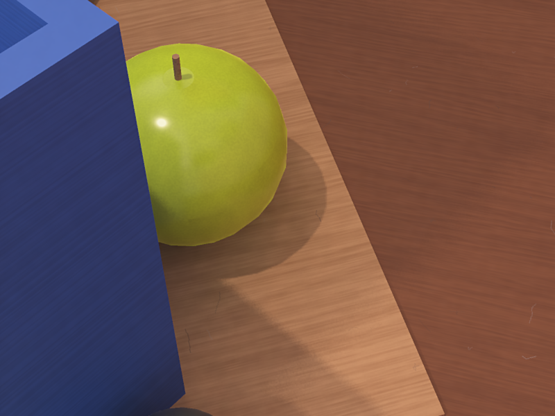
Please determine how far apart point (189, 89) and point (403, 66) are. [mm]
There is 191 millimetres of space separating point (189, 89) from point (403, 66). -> 191 millimetres.
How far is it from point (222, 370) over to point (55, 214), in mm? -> 184 millimetres.
